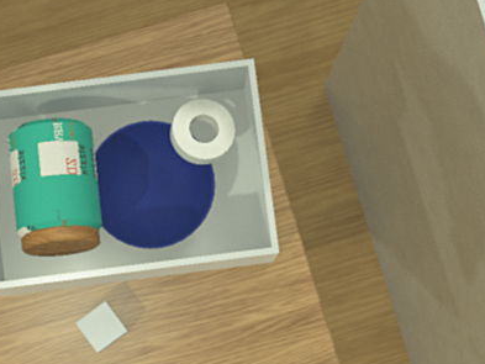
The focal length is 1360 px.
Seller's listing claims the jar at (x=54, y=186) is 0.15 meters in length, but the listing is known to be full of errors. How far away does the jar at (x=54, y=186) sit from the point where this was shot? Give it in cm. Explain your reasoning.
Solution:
Real size ~ 14.0 cm
Endpoints: (48, 118), (62, 254)
Size in the image = sqrt((62 - 48)**2 + (254 - 118)**2) = 137 px
Distance from the camera = focal length * real size / size in the image = 1360 * 14.0 / 137 = 139.0 cm
